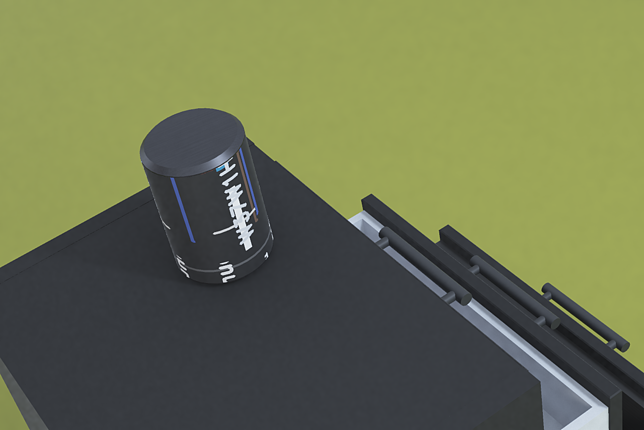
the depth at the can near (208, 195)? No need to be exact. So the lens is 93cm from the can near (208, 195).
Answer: 93cm
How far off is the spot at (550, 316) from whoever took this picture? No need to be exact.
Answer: 112cm
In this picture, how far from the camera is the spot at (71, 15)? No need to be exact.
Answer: 248cm
